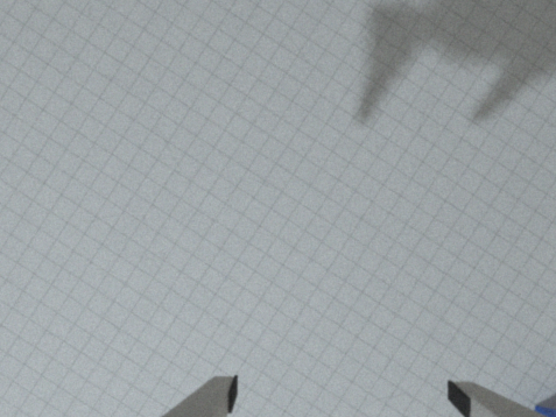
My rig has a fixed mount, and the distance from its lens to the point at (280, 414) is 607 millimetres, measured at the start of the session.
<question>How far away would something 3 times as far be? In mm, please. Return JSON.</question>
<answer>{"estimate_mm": 1821}</answer>
